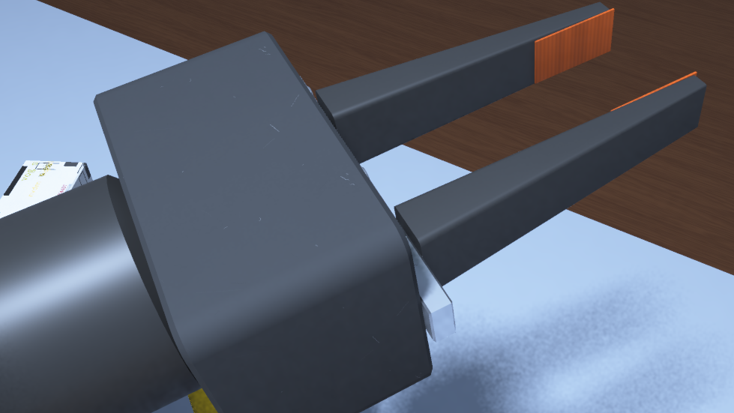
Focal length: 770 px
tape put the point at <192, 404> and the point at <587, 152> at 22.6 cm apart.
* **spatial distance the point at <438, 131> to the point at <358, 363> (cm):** 130.1
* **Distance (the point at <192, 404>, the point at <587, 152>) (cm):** 22.6
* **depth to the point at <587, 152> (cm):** 15.7
